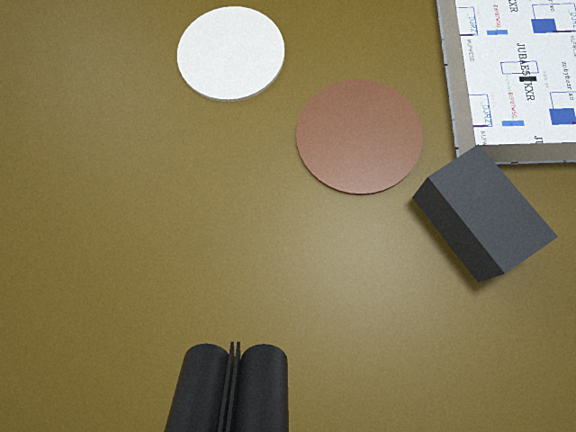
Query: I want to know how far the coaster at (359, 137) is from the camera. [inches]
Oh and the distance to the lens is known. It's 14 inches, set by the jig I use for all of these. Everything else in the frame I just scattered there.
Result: 14 inches
